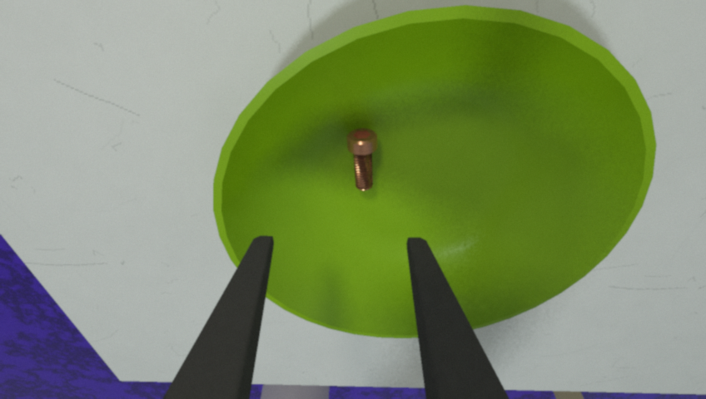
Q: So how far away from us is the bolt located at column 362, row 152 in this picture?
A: The bolt located at column 362, row 152 sits about 0.137 meters away.
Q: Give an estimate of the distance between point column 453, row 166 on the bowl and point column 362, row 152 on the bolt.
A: About 0.046 meters apart.
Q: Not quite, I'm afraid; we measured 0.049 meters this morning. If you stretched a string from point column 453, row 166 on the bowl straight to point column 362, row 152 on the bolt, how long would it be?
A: I get 0.049 meters.
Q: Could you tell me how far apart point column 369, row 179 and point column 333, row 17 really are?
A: It comes to 0.068 meters.
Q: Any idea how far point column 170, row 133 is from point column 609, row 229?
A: I get 0.198 meters.
